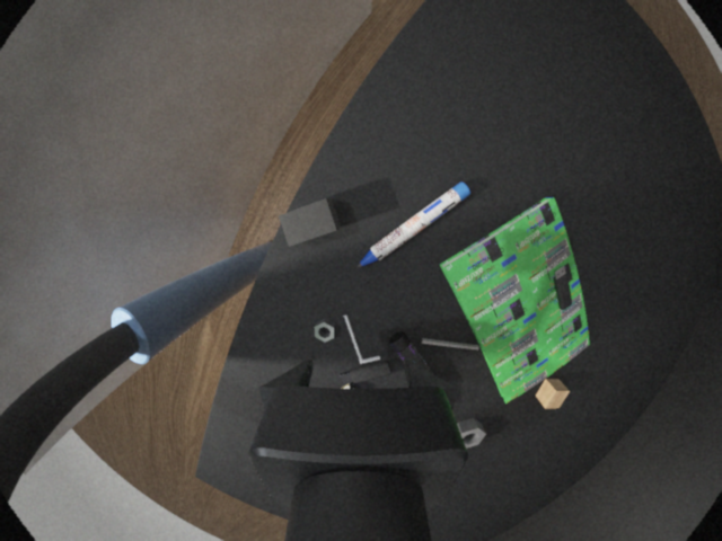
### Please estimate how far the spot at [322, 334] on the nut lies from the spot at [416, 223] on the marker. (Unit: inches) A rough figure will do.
Roughly 6 inches.

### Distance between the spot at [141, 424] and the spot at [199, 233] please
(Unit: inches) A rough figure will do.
approx 72 inches

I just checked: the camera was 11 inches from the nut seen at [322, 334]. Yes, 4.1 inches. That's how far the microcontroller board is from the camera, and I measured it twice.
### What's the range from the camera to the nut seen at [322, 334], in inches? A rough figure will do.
Based on your figure, 11 inches.

